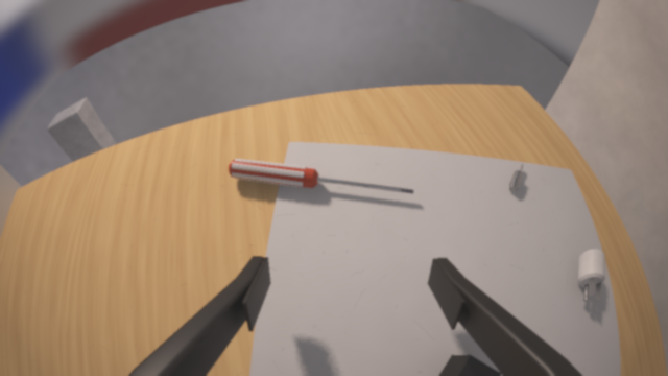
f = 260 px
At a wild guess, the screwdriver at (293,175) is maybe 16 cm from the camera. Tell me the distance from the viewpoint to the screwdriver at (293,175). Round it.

around 19 cm

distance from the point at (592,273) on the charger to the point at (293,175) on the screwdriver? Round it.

around 27 cm

